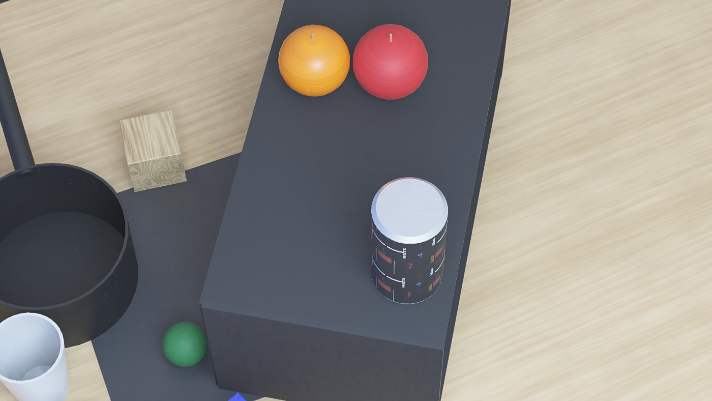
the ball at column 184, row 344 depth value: 1.5 meters
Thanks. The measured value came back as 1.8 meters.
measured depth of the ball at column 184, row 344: 1.8 meters
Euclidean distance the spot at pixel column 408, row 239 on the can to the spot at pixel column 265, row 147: 0.3 meters
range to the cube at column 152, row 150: 1.9 meters
